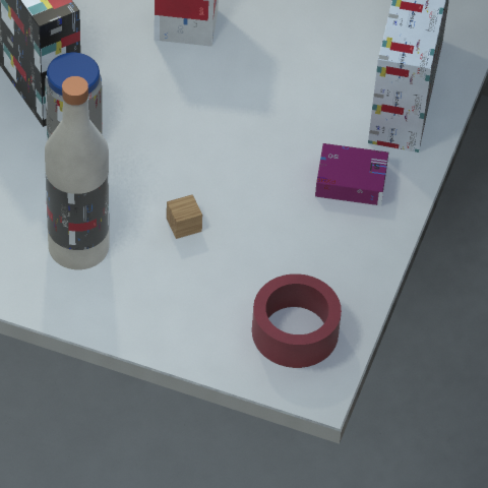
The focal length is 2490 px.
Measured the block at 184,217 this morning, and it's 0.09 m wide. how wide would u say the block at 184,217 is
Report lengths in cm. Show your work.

Physical span ~ 9.0 cm (your figure)
No estimate is needed, so the answer is 9.0 cm.
